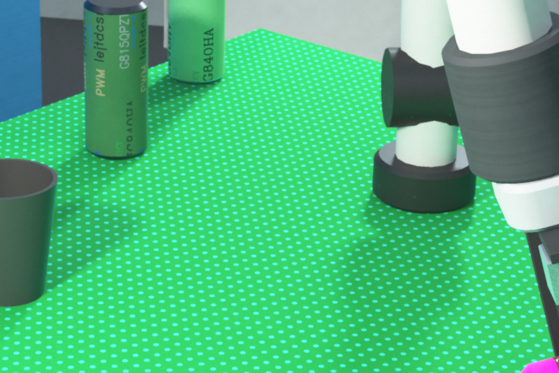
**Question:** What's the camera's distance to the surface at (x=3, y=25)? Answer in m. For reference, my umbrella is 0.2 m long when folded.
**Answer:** Approx. 2.12 m.

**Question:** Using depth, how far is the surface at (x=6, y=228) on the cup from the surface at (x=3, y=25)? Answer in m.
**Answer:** Approx. 0.83 m.

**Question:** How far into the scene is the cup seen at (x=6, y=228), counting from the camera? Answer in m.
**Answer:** Approx. 1.33 m.

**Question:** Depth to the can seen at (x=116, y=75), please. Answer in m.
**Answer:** Approx. 1.58 m.

